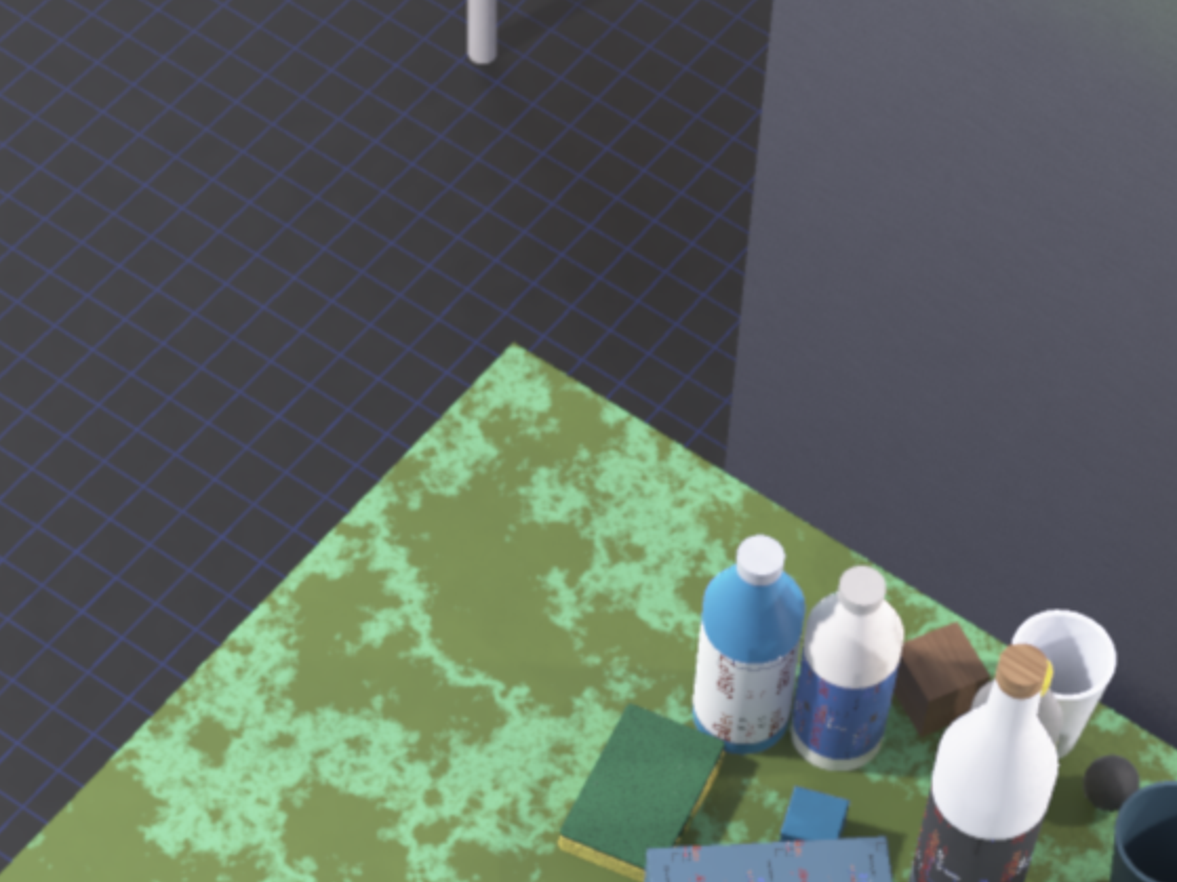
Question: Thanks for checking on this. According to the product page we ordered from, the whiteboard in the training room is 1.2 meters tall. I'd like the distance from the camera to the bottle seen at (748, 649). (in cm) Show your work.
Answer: Physical size: about 6.6 cm
Endpoints: (699, 640), (798, 650)
Size in the image = sqrt((798 - 699)^2 + (650 - 640)^2) = 100 px
Focal length: about 3220 px
Distance from the camera = focal length * physical size / size in the image = 3220 * 6.6 / 100 = 212.5 cm
